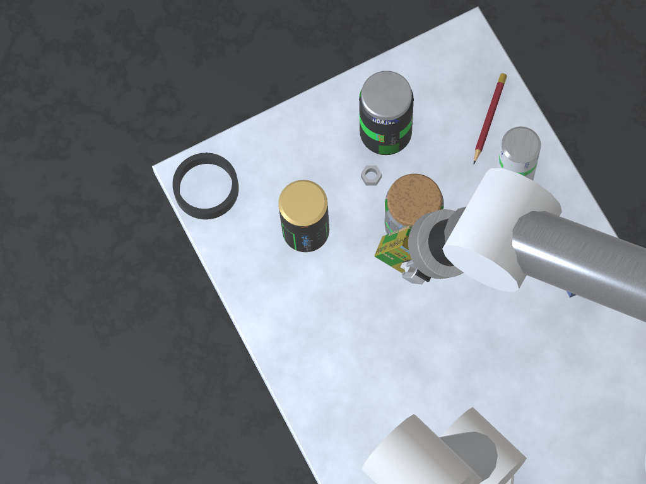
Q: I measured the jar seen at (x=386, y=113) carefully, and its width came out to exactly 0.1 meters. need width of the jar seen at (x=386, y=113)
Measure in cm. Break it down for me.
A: Physical span = 10.0 cm (from the question)
So the width is 10.0 cm.
